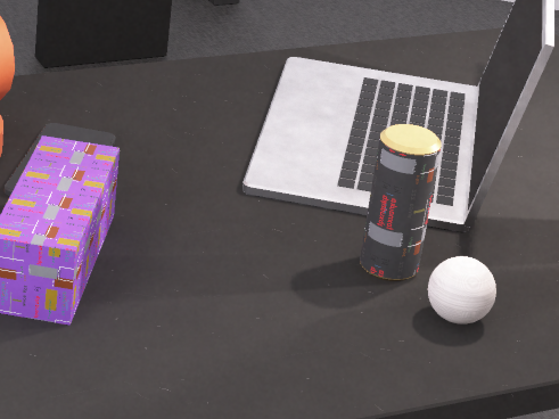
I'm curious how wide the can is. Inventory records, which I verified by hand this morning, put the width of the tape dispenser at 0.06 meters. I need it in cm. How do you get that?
Distance ≈ 146.4 cm
Endpoints: (370, 197), (429, 208)
Size in the image = √((429 - 370)² + (208 - 197)²) = 60 px
Focal length ≈ 1680 px
Actual size = distance × size in the image / focal length = 146.4 × 60 / 1680 = 5.2 cm
